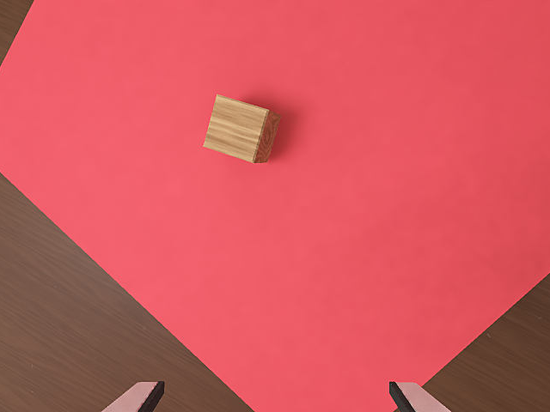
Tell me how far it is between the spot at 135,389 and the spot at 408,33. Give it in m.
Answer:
around 0.206 m
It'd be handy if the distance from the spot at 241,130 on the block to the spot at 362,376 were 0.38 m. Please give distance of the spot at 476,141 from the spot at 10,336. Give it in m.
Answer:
around 0.356 m
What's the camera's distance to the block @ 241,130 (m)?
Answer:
around 0.195 m
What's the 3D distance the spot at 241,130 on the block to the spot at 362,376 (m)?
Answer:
around 0.164 m
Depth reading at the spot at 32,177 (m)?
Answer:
around 0.268 m
